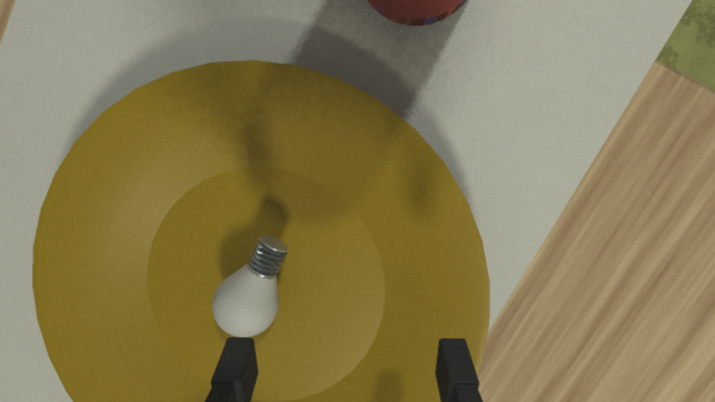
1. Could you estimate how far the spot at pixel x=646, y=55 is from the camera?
173 millimetres.
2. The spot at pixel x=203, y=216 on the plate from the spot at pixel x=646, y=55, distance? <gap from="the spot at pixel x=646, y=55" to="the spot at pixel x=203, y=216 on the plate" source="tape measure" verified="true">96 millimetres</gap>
96 millimetres.
